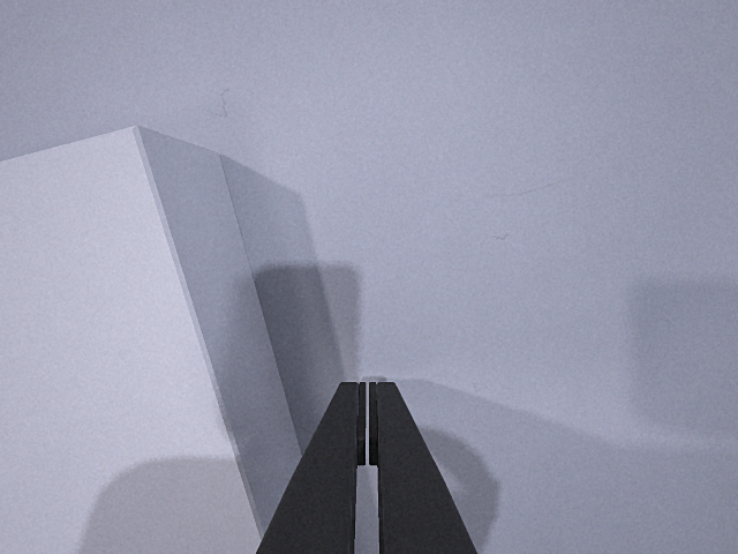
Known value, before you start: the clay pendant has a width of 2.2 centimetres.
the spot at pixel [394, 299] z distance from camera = 10.4 centimetres.
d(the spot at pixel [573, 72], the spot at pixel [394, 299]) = 7.8 centimetres.
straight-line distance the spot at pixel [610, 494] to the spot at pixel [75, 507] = 15.7 centimetres.
